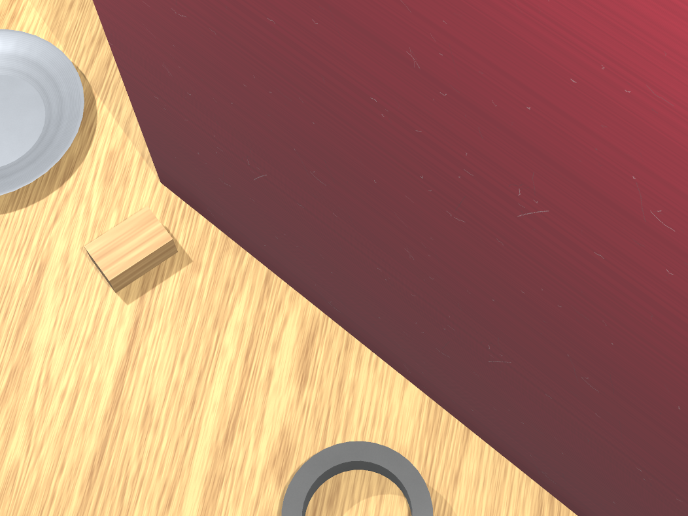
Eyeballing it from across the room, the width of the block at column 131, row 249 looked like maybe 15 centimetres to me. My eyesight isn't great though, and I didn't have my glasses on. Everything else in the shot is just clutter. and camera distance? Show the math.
Actual size ≈ 5.8 cm
Edges: (99, 270), (163, 227)
Apparent size = √((163 − 99)² + (270 − 227)²) = 77 px
Focal length ≈ 1190 px
Depth = focal length × actual size / apparent size = 1190 × 5.8 / 77 = 89.6 cm
